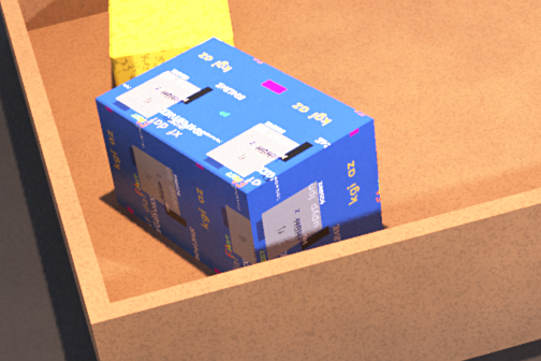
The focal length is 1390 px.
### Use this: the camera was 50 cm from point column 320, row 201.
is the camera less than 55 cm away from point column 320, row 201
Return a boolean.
true

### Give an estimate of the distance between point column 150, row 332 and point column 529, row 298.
approximately 13 cm

